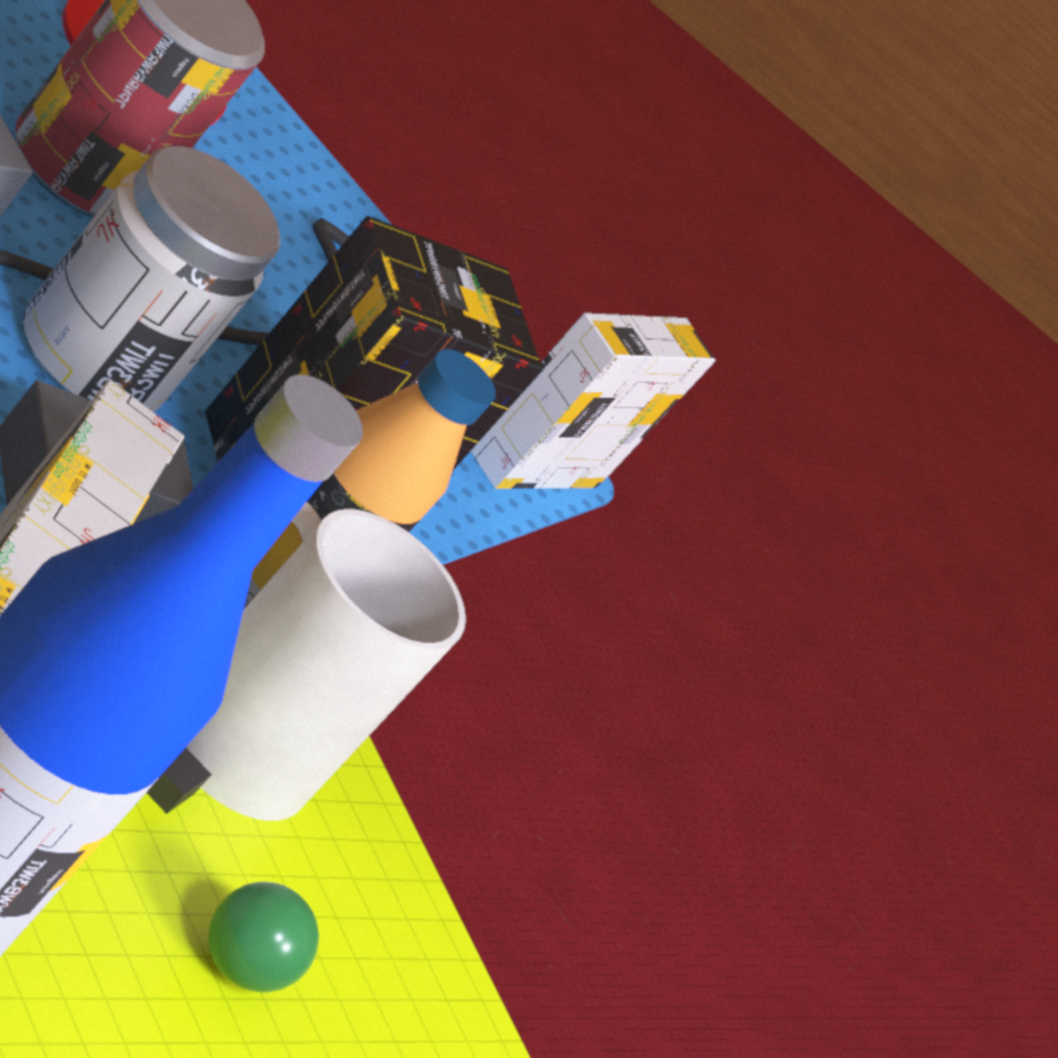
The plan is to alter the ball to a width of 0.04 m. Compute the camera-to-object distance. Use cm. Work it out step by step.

Physical span ≈ 4.1 cm
Edge pixels: (225, 898), (302, 975)
Span in pixels = sqrt((302 - 225)^2 + (975 - 898)^2) = 109 px
Focal length ≈ 3800 px
Distance from the camera = focal length * physical span / span in pixels = 3800 * 4.1 / 109 = 142.9 cm
